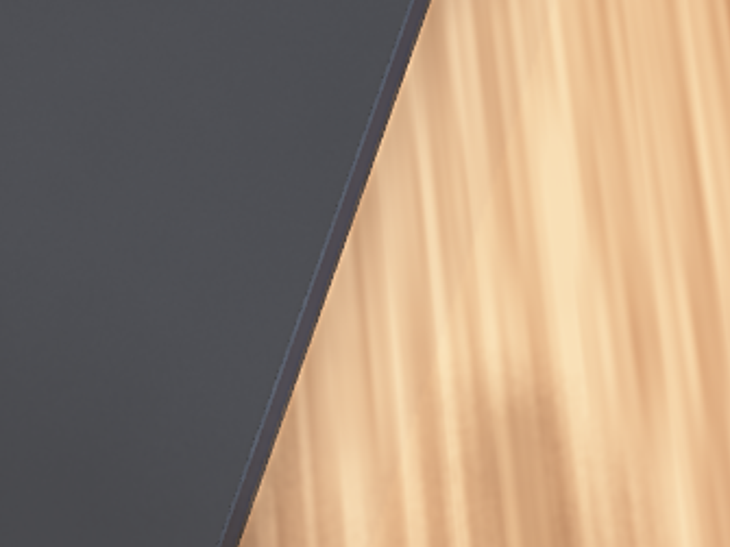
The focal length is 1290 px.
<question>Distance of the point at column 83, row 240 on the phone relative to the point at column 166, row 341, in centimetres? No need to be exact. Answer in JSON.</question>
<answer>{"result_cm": 2}</answer>
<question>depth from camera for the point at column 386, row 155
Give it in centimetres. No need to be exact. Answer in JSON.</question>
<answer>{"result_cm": 19}</answer>
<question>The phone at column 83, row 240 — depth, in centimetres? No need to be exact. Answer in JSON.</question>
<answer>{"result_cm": 18}</answer>
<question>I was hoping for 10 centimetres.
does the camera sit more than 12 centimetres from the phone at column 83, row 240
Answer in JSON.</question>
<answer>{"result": true}</answer>
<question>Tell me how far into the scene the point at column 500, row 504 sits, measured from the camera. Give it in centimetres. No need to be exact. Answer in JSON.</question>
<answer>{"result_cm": 18}</answer>
